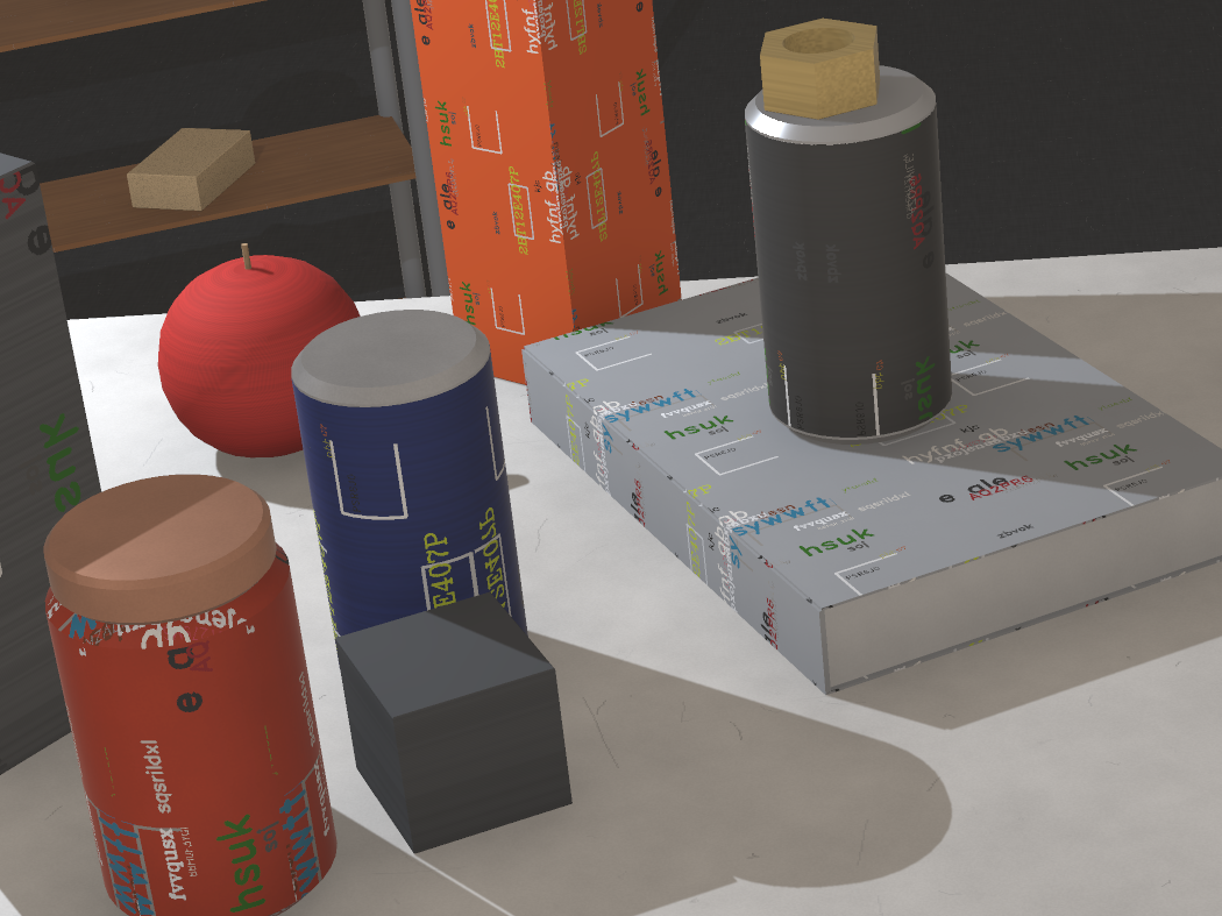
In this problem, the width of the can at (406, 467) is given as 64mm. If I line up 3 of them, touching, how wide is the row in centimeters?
19.2 cm

